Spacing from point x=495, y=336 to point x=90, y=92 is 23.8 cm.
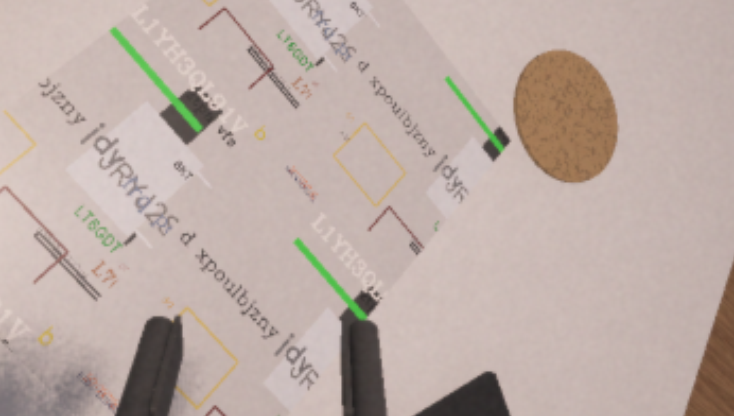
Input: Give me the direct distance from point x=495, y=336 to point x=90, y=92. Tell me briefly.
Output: The distance from point x=495, y=336 to point x=90, y=92 is 23.8 cm.
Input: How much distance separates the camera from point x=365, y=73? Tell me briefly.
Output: In camera coordinates, point x=365, y=73 has a depth of 37.8 cm.
